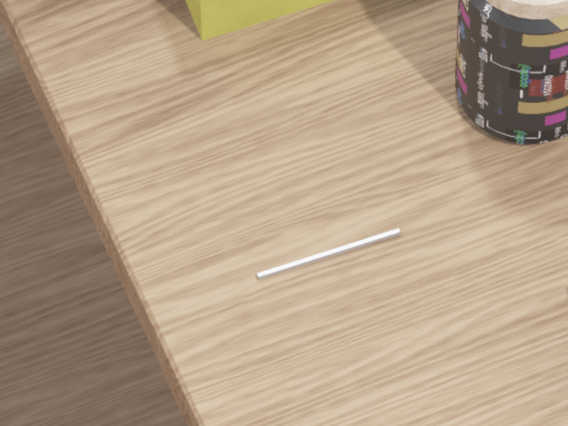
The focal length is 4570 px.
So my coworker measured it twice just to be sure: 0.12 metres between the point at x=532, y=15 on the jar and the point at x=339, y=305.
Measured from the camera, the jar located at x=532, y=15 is 1.46 metres away.
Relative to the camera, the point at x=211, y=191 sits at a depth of 1.53 metres.
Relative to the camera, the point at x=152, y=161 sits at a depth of 1.53 metres.
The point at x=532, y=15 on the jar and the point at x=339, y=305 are 0.12 metres apart.
